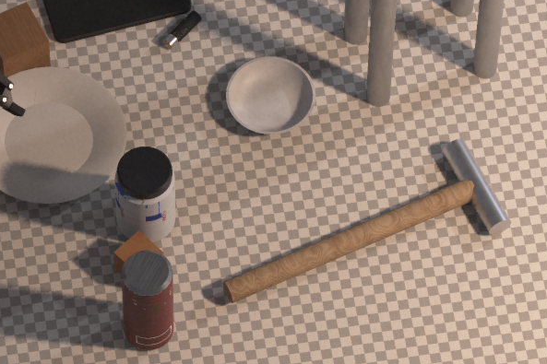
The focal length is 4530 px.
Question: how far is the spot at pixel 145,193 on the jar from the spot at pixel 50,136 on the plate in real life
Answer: 0.2 m.

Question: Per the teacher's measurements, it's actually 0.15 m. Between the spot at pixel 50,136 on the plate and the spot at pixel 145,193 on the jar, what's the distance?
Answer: 0.15 m.

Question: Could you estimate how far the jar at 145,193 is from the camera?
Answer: 3.6 m.

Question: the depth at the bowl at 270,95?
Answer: 3.74 m.

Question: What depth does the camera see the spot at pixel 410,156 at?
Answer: 3.72 m.

